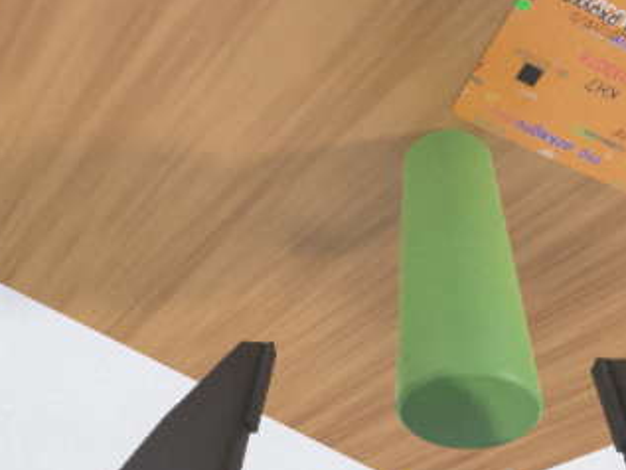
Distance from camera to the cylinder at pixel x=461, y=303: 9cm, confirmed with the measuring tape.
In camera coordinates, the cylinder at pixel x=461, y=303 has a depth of 9cm.
